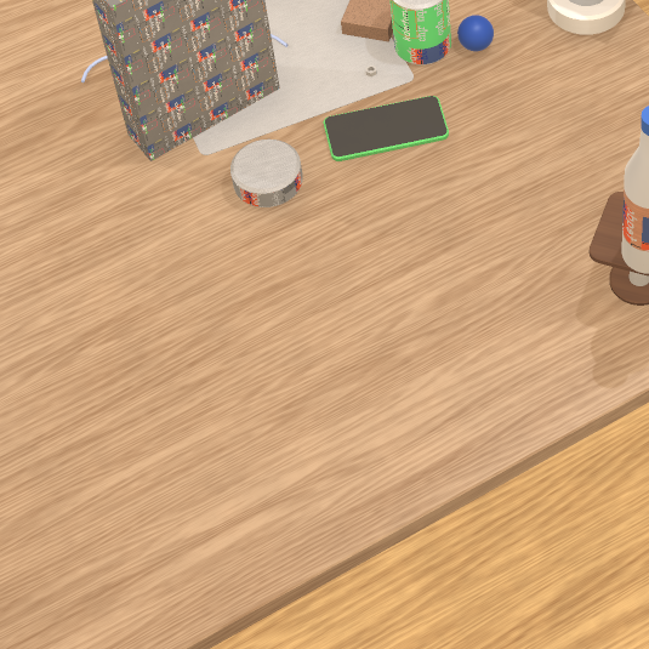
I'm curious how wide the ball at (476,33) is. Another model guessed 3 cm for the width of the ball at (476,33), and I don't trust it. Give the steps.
Distance ≈ 240.0 cm
Endpoints: (463, 45), (487, 20)
Size in the image = sqrt((487 - 463)^2 + (45 - 20)^2) = 35 px
Focal length ≈ 1880 px
Real size = distance * size in the image / focal length = 240.0 * 35 / 1880 = 4.5 cm
